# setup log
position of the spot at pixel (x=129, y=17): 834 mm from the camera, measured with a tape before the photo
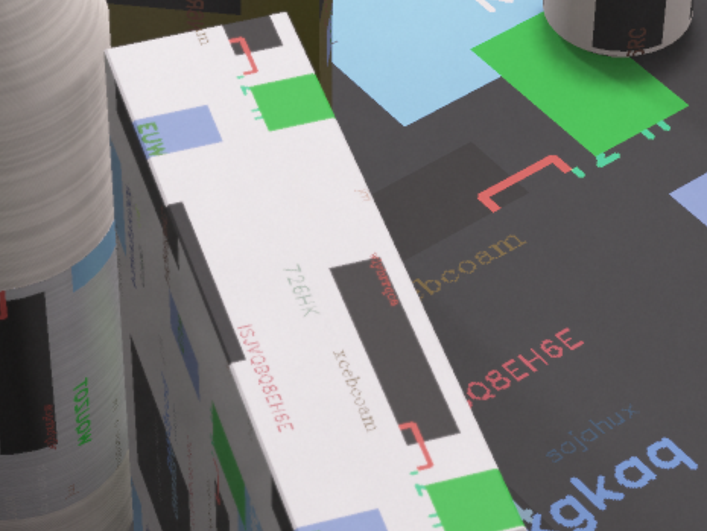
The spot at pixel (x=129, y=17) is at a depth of 834 mm.
